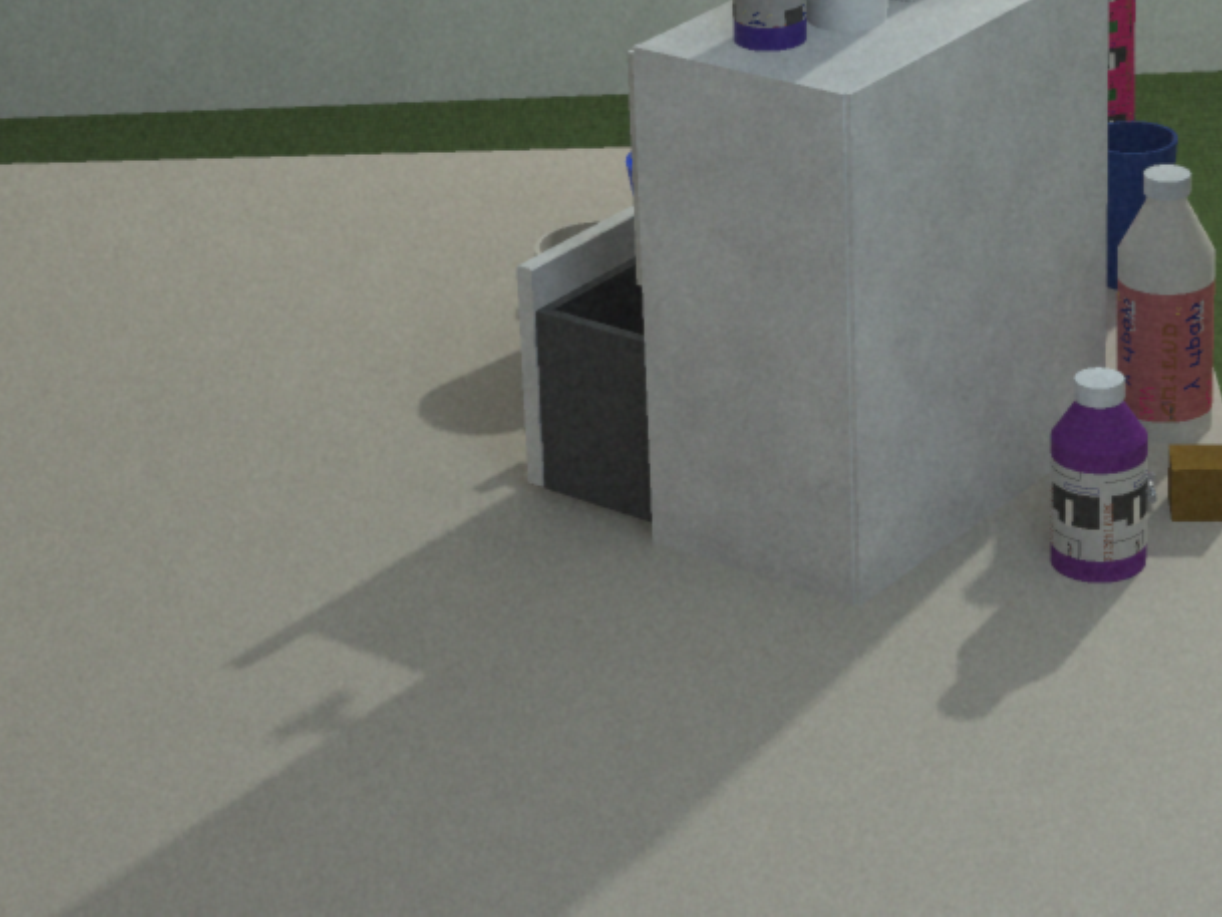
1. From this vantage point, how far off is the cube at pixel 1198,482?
2.4 meters
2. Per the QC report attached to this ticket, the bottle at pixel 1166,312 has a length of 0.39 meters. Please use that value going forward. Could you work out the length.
0.39 meters
